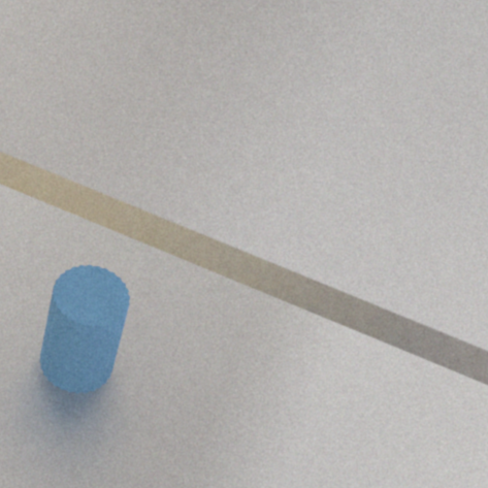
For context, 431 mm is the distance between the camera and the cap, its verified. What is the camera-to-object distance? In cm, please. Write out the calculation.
Distance = 43.1 cm (from the question)
No estimate is needed, so the answer is 43.1 cm.
